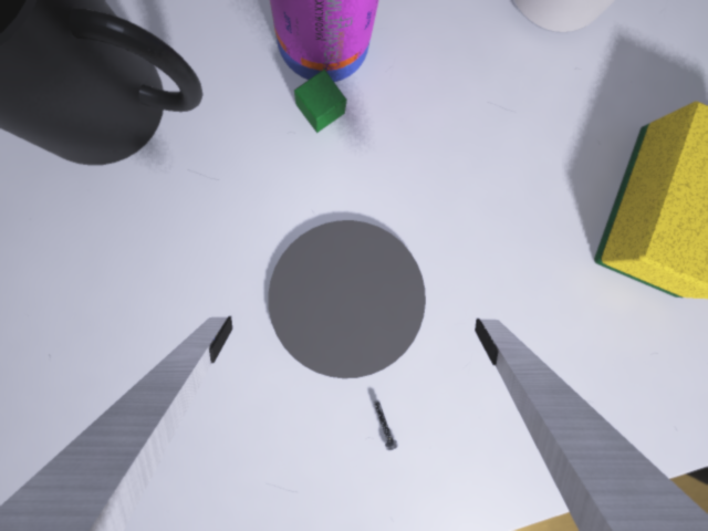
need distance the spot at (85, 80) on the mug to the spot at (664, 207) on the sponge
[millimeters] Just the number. 284
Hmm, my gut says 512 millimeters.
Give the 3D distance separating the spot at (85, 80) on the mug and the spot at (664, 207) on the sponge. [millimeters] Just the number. 284
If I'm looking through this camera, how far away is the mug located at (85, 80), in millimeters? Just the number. 169
